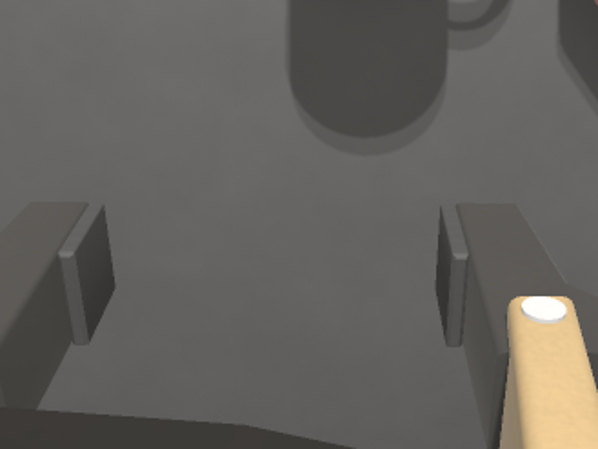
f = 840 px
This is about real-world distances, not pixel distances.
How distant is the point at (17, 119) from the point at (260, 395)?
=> 243 millimetres
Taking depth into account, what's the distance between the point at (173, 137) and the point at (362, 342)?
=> 186 millimetres
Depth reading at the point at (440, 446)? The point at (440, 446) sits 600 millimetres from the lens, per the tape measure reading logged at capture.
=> 600 millimetres
